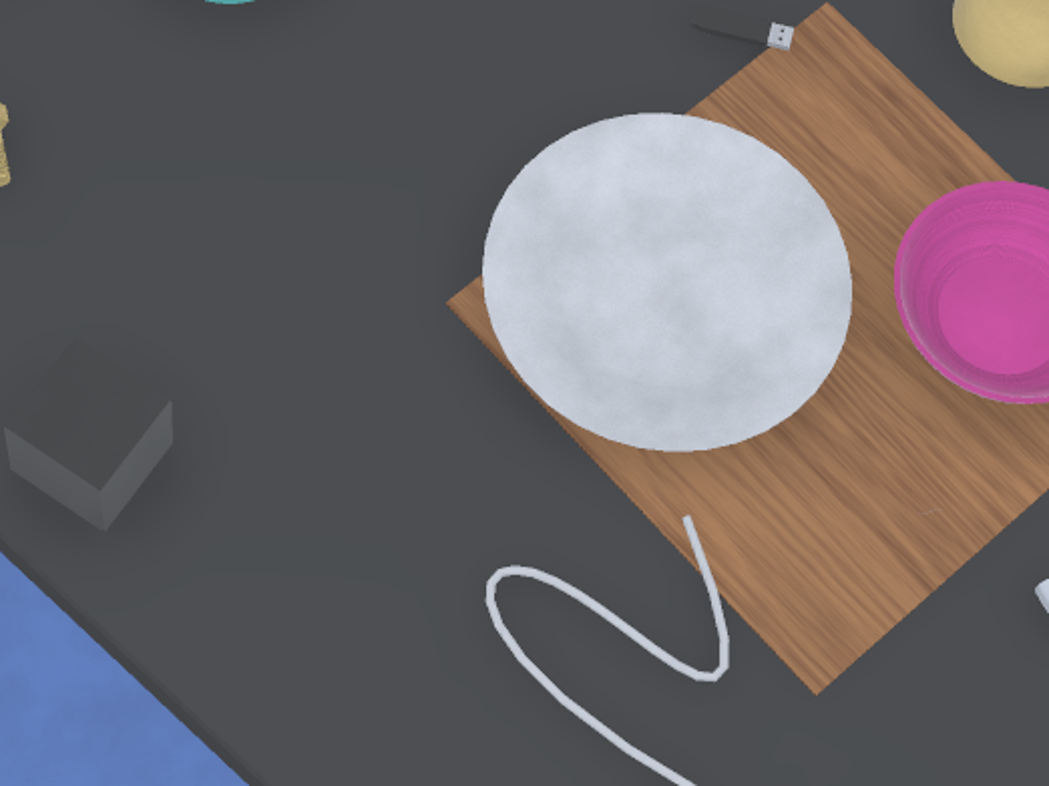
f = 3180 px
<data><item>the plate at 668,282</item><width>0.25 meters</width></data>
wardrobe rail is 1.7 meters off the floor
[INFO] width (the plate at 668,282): 0.25 meters.
